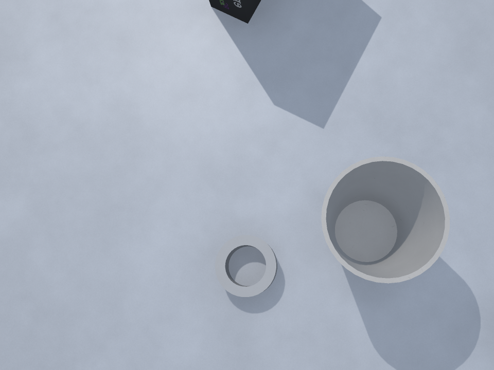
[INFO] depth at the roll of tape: 39 cm
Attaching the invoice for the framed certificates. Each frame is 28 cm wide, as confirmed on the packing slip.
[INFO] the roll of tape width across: 5 cm
